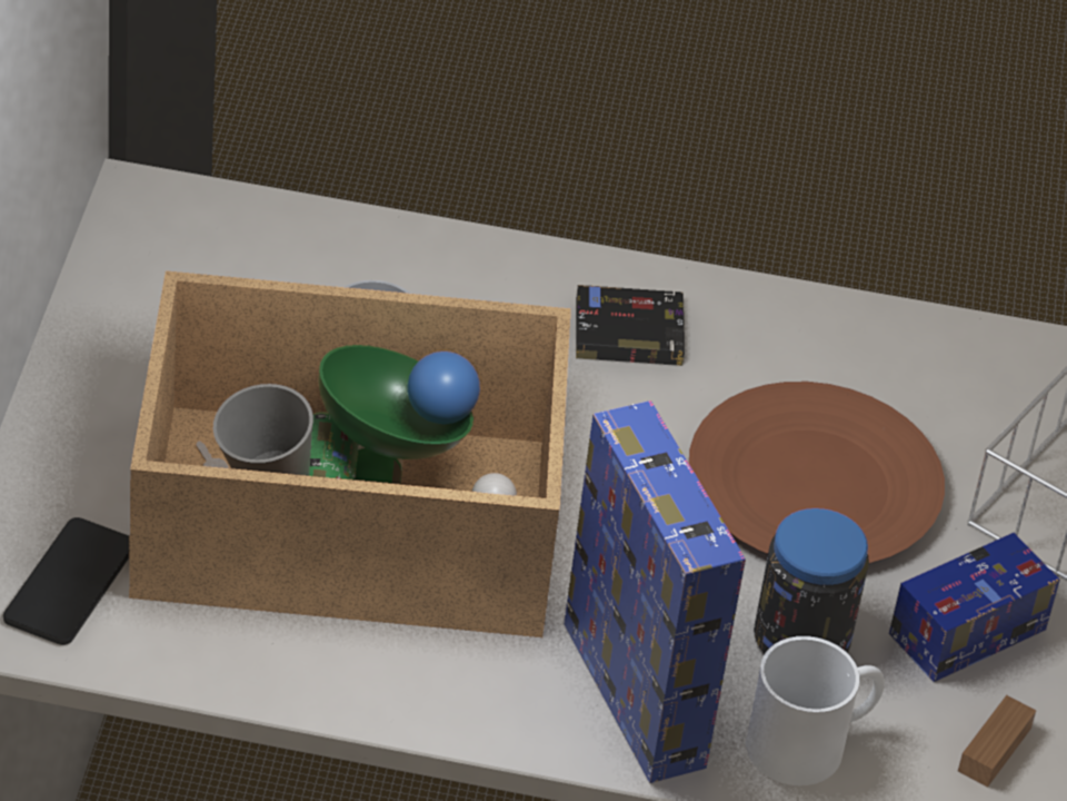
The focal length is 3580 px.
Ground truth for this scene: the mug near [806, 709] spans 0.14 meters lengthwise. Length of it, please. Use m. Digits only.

0.14

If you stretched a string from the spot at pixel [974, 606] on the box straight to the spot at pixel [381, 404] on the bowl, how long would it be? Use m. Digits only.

0.62

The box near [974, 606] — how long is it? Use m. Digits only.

0.16

